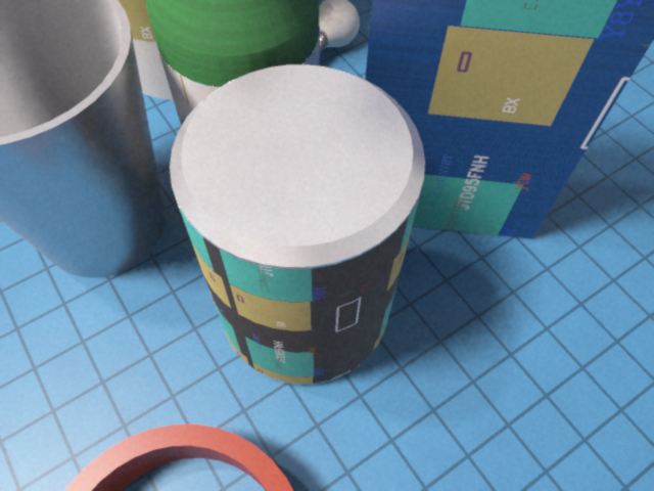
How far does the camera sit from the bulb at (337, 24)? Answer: roughly 0.325m
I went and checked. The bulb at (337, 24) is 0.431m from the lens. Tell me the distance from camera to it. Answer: 0.431m
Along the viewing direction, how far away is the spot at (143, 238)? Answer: roughly 0.346m
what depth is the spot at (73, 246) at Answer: roughly 0.312m
